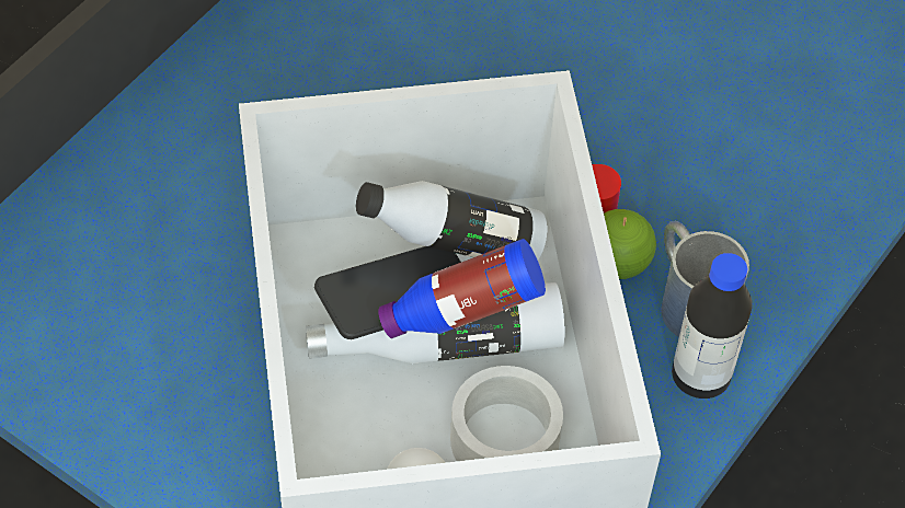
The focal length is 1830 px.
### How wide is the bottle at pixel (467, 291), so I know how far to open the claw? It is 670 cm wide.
I think there's been a mix-up: it looks like 5 cm, not 670 cm.

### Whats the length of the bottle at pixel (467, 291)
14 cm

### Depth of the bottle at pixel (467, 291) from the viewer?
154 cm

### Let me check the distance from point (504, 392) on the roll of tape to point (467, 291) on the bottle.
14 cm

